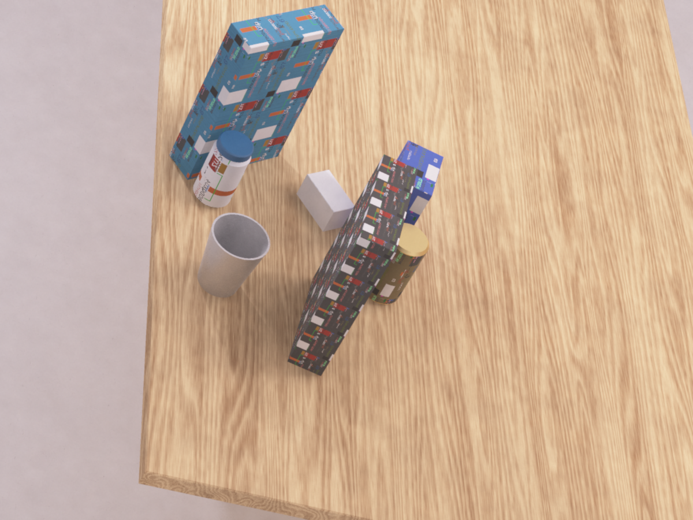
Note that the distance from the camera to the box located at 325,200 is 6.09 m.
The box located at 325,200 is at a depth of 6.09 m.
